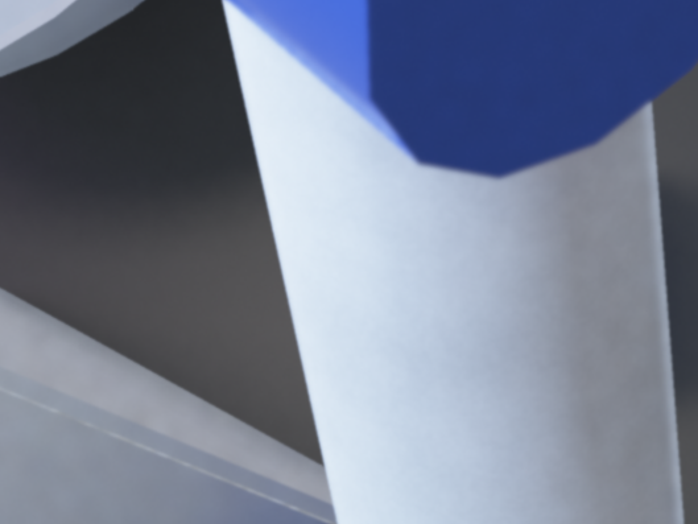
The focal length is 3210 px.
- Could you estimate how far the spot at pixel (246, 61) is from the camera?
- 351 mm
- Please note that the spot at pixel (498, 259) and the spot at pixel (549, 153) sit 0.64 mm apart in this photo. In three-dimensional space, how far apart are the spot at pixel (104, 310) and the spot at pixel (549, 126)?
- 360 mm
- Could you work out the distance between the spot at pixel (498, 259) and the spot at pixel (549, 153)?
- That 0.64 mm doesn't fit this picture. I'd estimate 30 mm.
